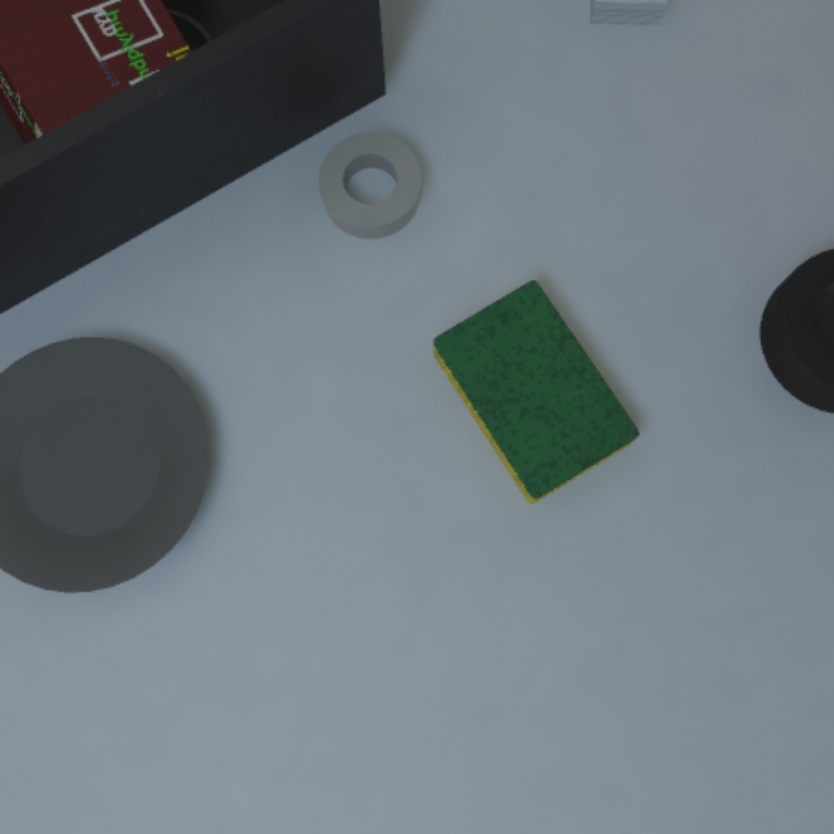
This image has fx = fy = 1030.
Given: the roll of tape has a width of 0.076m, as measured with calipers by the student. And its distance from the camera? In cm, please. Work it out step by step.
True size ≈ 7.6 cm, as given
Edges: (319, 185), (420, 185)
Apparent size = 420 - 319 = 101 px
Distance = focal length * true size / apparent size = 1030 * 7.6 / 101 = 77.5 cm
